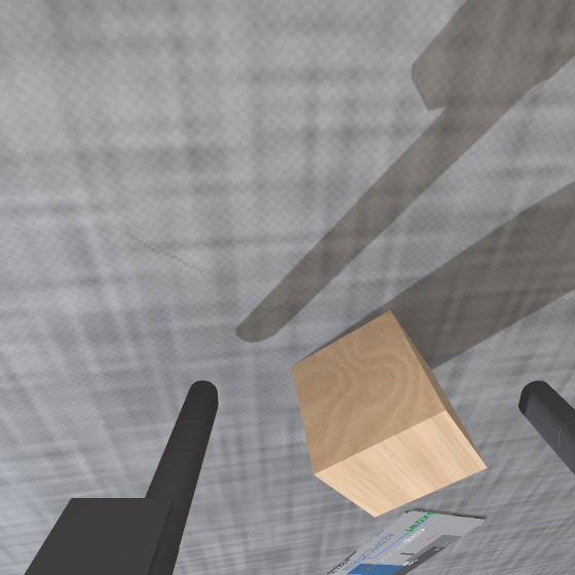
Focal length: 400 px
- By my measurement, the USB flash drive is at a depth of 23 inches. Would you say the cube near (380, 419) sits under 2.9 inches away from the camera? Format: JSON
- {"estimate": false}
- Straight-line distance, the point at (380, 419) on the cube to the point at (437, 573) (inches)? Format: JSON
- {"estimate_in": 9.1}
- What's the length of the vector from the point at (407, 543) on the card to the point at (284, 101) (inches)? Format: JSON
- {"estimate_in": 9}
